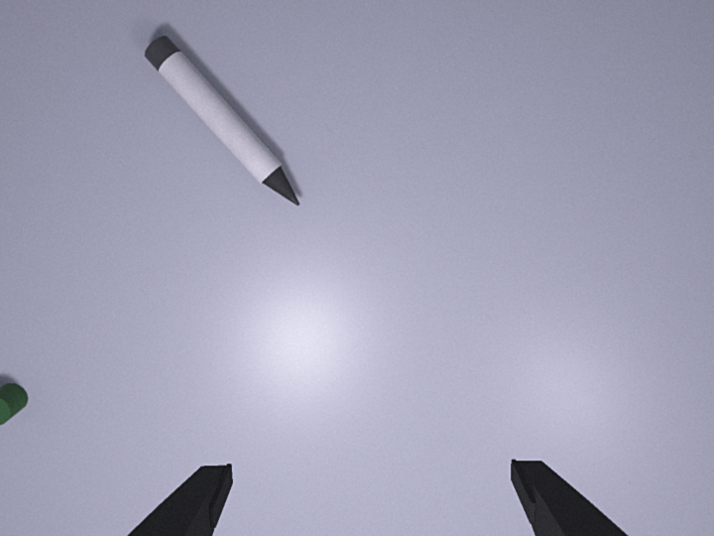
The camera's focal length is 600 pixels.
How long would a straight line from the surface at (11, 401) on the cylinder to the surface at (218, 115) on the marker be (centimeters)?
23.4 cm.

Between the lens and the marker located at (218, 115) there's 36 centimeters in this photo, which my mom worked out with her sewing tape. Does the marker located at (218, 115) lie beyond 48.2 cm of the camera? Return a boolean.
False

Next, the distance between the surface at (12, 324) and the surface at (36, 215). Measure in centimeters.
7.8 cm.

